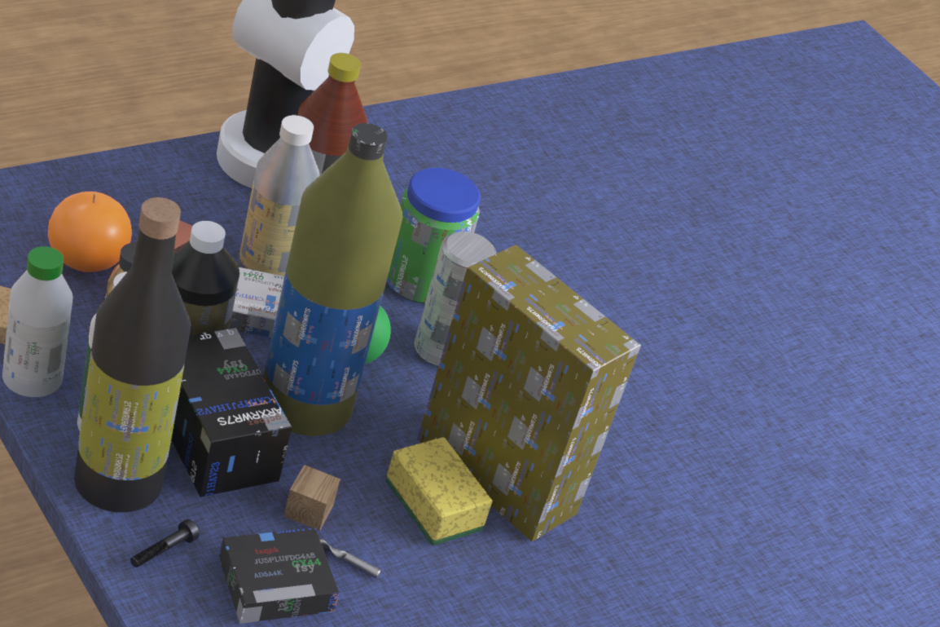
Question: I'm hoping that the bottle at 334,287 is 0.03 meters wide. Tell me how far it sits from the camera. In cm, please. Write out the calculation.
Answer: True span ≈ 8.6 cm
Edge pixels: (286, 267), (383, 291)
Apparent span = sqrt((383 - 286)^2 + (291 - 267)^2) = 100 px
Focal length ≈ 1960 px
Distance from the camera = focal length * true span / apparent span = 1960 * 8.6 / 100 = 168.6 cm
